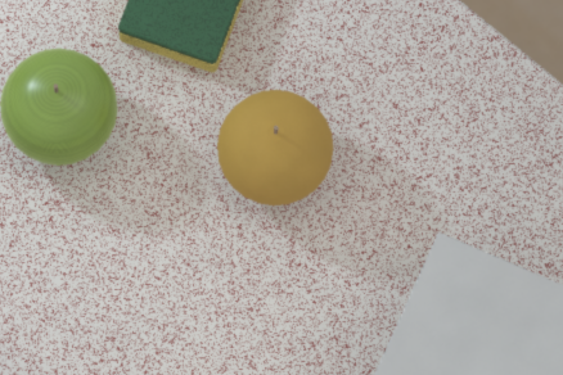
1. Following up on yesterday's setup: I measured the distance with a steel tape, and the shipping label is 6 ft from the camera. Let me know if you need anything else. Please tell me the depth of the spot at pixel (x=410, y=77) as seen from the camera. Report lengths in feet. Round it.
8 ft.
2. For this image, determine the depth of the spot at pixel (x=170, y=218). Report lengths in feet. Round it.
8 ft.
